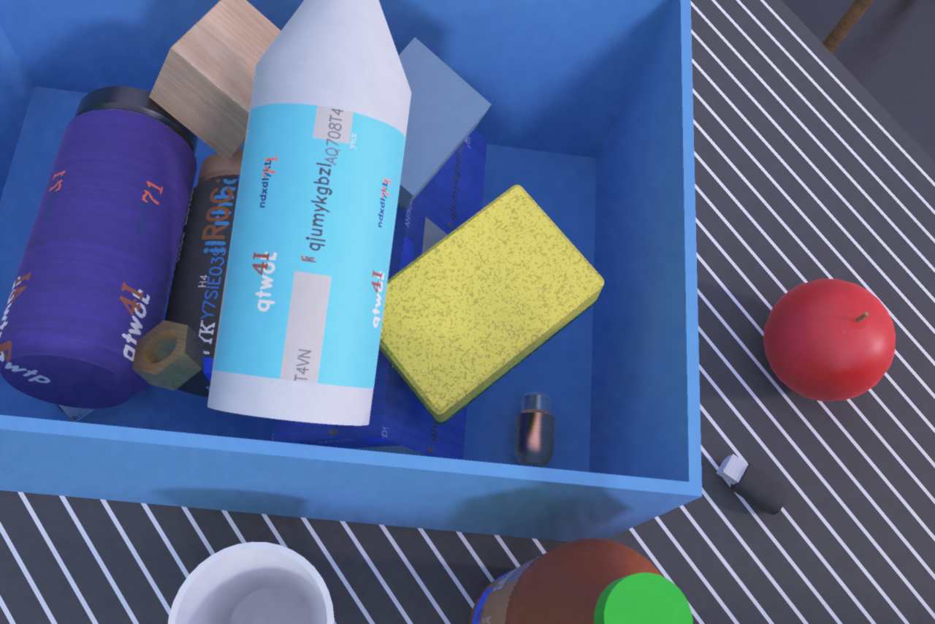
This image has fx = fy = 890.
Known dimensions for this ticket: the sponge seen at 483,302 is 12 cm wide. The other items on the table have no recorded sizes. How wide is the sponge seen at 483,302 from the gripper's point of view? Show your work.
Real size ≈ 12.0 cm (given)
So the width is 12.0 cm.
